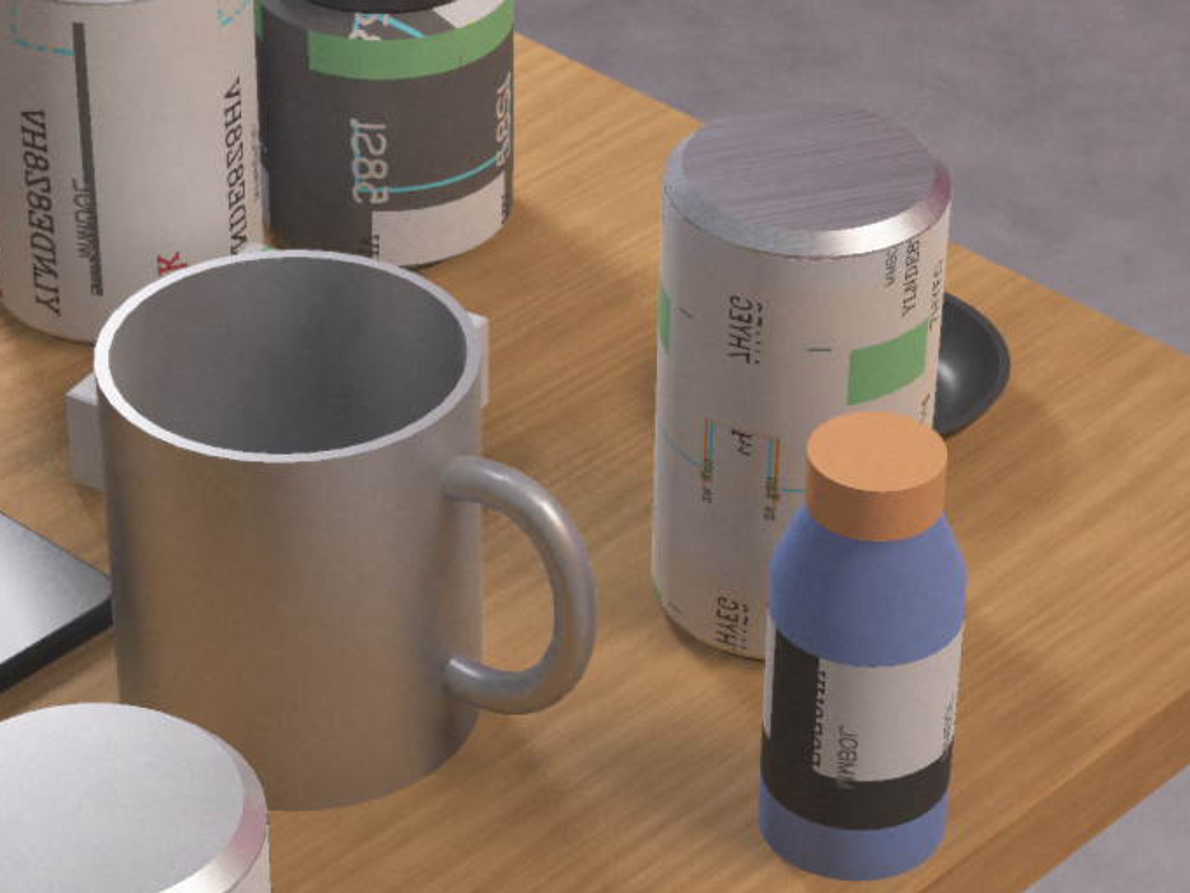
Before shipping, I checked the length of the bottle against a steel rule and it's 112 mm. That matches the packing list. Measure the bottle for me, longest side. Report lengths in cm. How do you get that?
Physical span ~ 11.2 cm (given)
Answer: 11.2 cm
